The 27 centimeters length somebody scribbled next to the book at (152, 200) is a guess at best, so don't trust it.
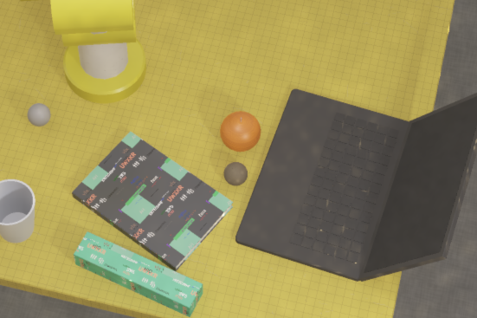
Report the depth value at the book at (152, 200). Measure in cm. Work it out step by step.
True span ≈ 22.3 cm
Edge pixels: (101, 162), (205, 238)
Span in pixels = √((205 − 101)² + (238 − 162)²) = 129 px
Focal length ≈ 1200 px
Distance from the camera = focal length × true span / span in pixels = 1200 × 22.3 / 129 = 207.4 cm
